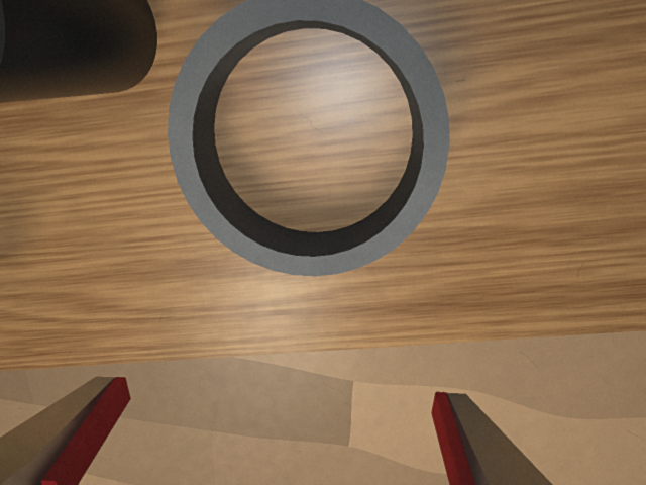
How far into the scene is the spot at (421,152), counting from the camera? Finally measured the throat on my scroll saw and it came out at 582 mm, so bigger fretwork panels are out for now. Its depth is about 131 mm.
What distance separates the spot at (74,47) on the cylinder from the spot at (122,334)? My estimate is 138 mm.
